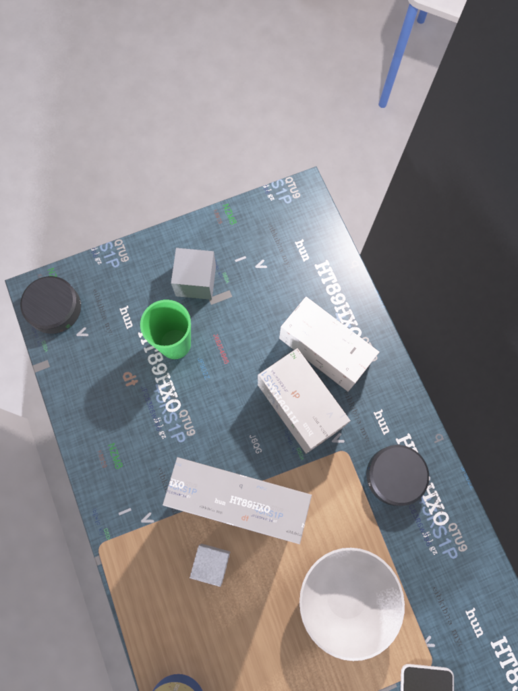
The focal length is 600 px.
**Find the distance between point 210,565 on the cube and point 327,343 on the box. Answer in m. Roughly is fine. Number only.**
0.35

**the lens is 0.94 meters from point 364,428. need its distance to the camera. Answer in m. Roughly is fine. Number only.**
0.94

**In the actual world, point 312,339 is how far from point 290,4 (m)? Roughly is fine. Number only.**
1.84

